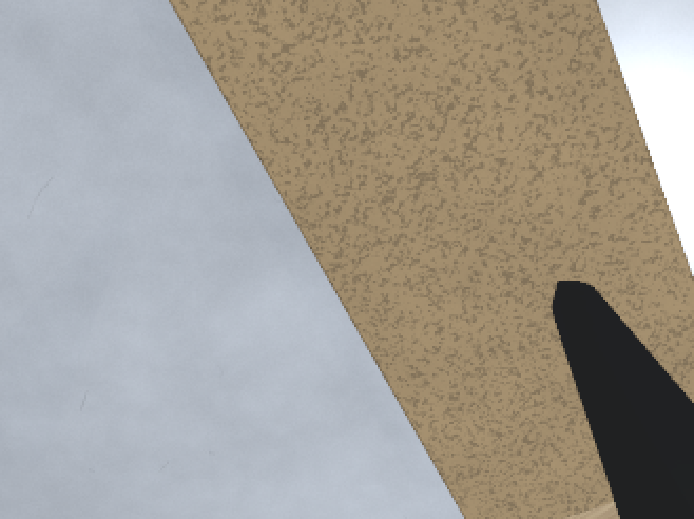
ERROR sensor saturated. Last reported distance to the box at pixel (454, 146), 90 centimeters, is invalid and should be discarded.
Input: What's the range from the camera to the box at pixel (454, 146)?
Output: 30.1 centimeters
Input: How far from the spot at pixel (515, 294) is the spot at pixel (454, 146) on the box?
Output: 5.8 centimeters
